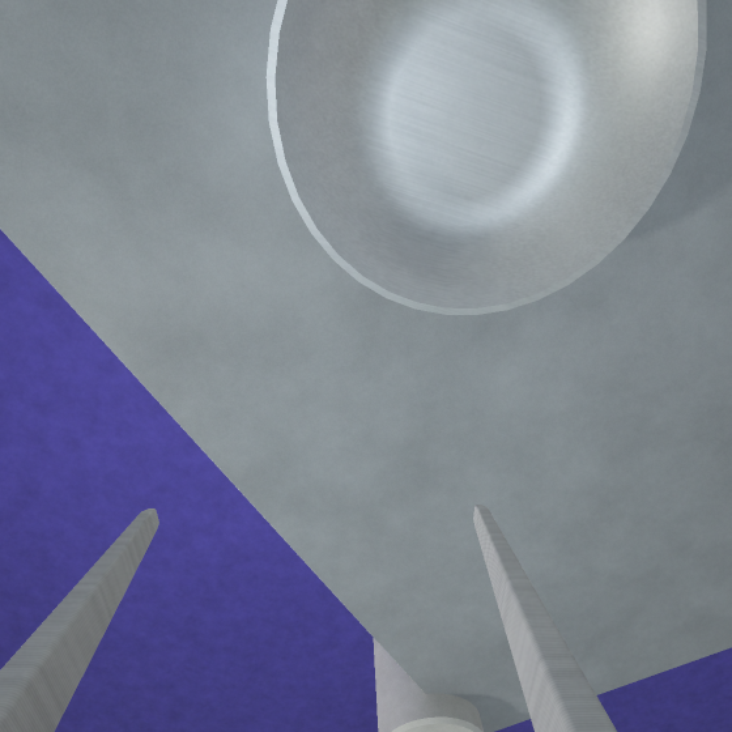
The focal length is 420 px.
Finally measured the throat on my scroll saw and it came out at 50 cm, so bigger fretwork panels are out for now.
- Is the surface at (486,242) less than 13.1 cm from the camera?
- No.
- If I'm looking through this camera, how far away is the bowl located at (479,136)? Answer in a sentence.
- The distance between the lens and the bowl located at (479,136) is 18.4 cm.
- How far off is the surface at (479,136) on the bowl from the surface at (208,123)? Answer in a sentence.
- A straight line from the surface at (479,136) on the bowl to the surface at (208,123) would be 11.7 cm long.
